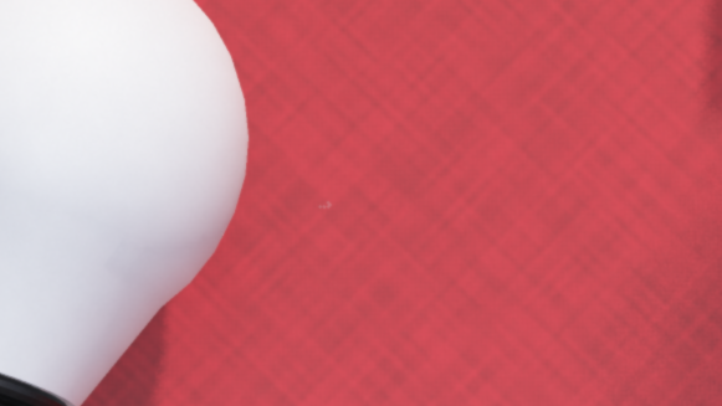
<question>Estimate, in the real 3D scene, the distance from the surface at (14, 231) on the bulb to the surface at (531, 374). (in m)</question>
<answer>0.076</answer>
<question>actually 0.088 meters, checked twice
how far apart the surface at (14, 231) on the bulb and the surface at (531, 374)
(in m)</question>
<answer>0.088</answer>
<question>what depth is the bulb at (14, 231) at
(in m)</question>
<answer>0.464</answer>
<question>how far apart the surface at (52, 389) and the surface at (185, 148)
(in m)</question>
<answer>0.037</answer>
